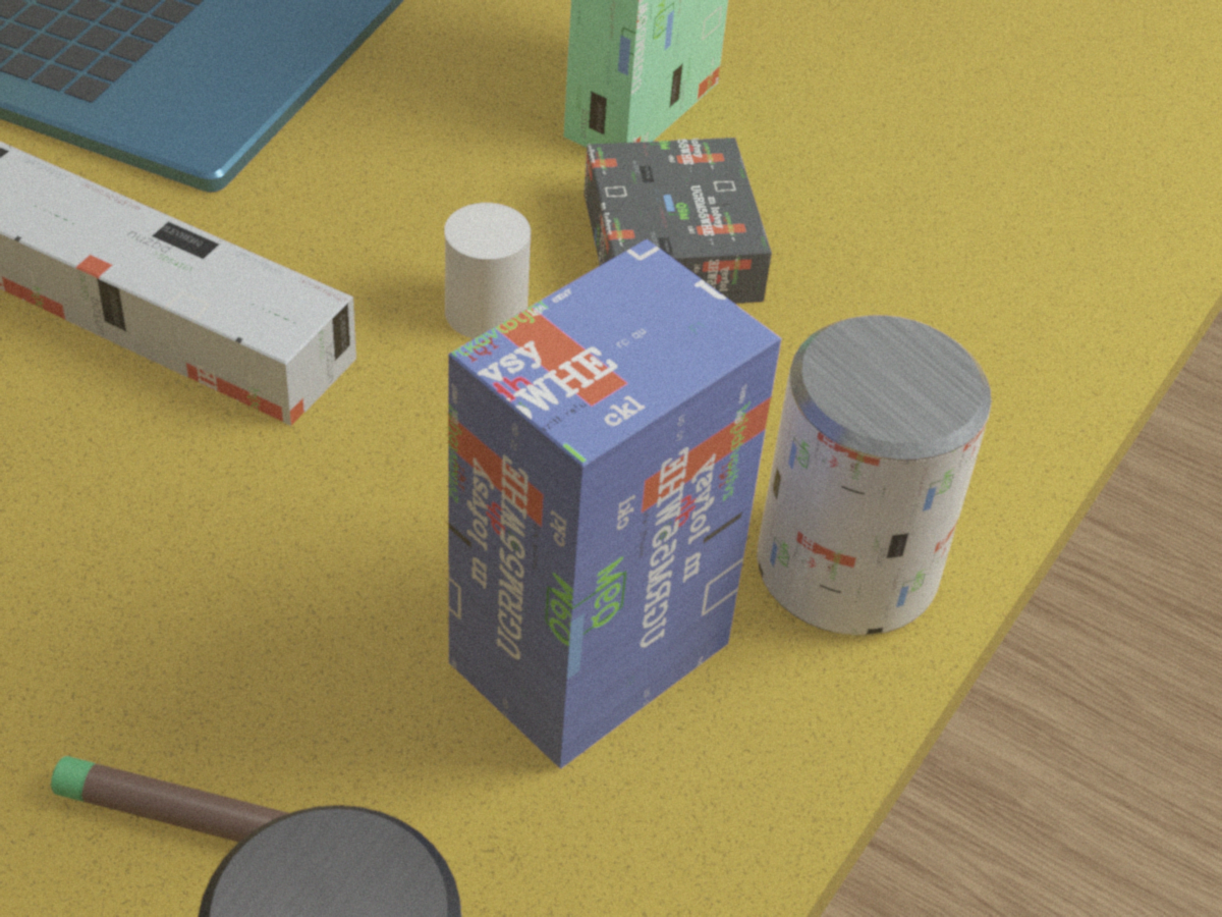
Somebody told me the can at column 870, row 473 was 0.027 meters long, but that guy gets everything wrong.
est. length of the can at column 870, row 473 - 0.125 meters
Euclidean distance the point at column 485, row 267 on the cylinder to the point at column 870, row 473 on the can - 0.222 meters
